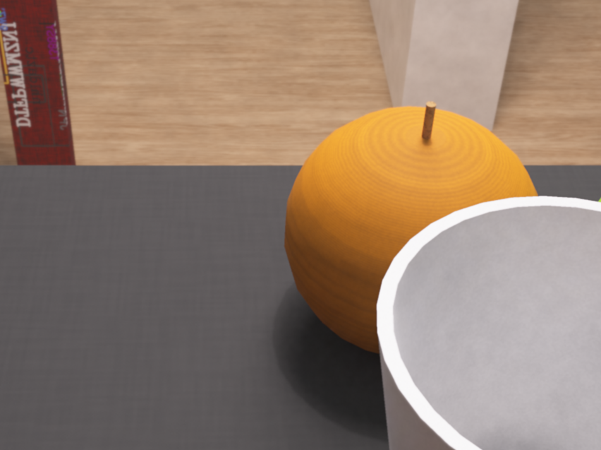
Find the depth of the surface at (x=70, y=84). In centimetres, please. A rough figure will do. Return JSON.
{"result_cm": 181}
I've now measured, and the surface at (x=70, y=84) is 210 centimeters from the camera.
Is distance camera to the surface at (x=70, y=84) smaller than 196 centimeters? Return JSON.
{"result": false}
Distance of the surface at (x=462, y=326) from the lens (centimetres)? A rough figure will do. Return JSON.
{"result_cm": 29}
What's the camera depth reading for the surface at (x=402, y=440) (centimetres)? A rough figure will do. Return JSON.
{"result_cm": 24}
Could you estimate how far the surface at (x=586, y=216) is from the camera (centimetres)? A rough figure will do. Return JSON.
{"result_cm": 27}
